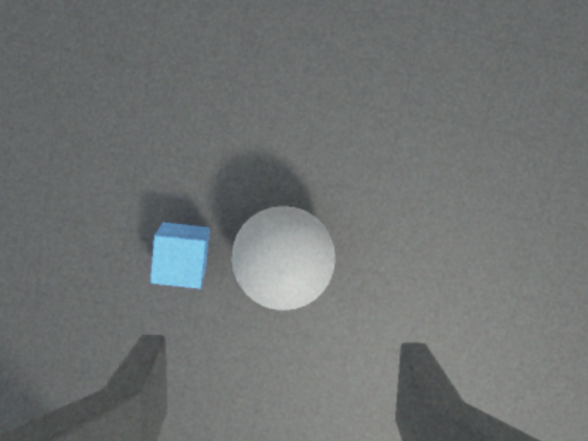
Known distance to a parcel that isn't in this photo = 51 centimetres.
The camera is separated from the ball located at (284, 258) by 31.5 centimetres.
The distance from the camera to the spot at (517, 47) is 35.5 centimetres.
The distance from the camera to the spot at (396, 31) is 34.8 centimetres.
